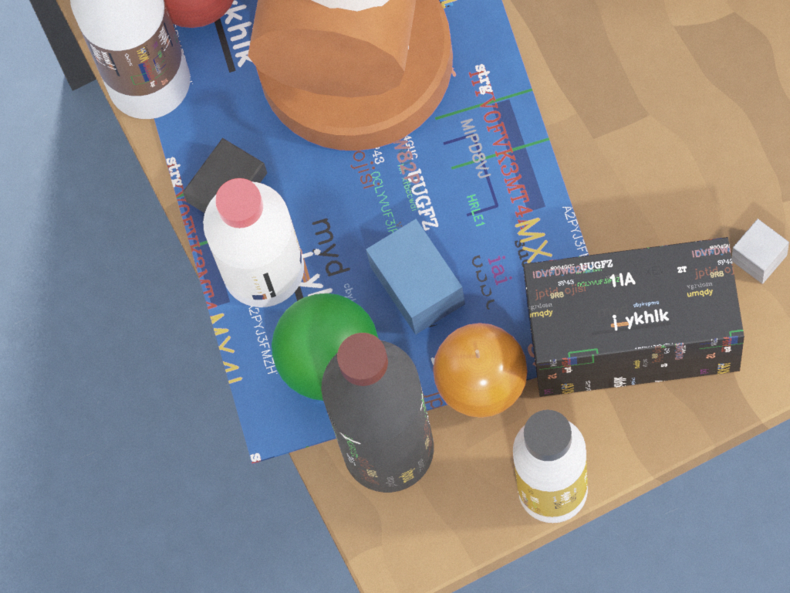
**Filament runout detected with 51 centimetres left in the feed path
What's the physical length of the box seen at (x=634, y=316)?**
About 14 centimetres.

